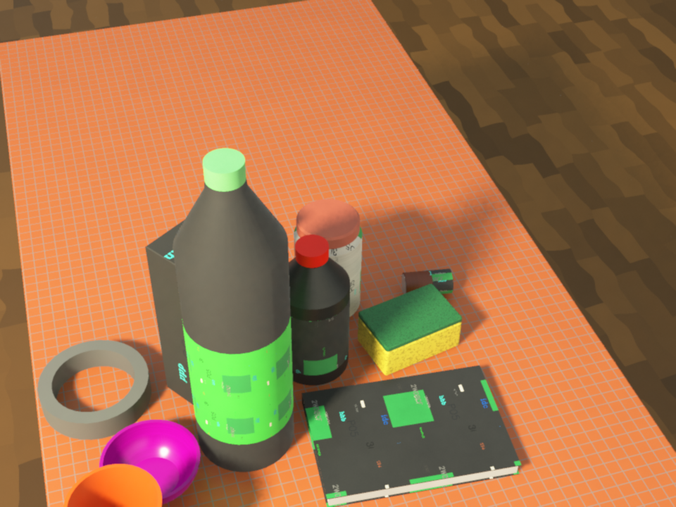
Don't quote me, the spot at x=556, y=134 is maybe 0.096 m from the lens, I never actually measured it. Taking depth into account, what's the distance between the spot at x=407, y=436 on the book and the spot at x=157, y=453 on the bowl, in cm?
22.4 cm
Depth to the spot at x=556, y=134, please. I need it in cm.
251.5 cm
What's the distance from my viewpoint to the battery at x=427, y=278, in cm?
104.6 cm
